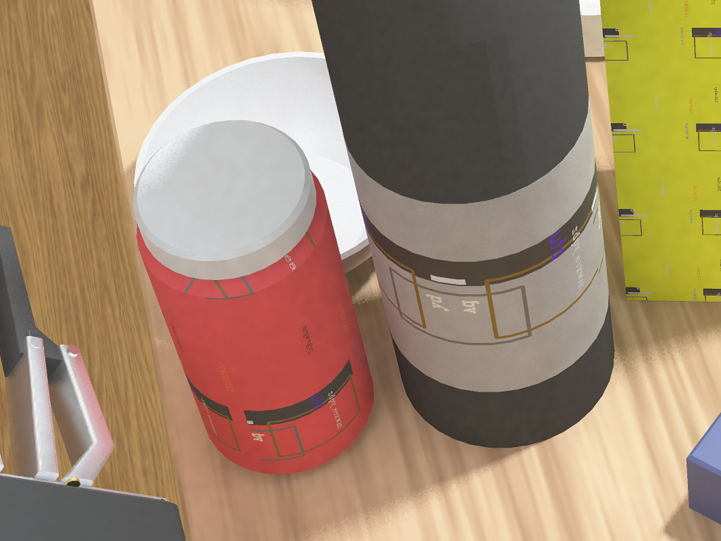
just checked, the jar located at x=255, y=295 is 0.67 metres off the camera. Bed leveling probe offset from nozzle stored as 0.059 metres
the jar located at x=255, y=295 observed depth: 0.67 metres
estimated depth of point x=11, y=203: 1.831 metres
